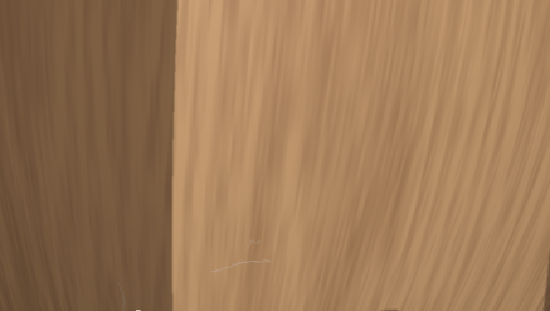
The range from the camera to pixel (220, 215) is 6 in.
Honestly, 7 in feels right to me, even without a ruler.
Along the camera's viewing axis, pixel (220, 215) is 6 in out.
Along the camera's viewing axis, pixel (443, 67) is 5 in out.
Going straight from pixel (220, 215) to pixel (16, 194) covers 3 in.
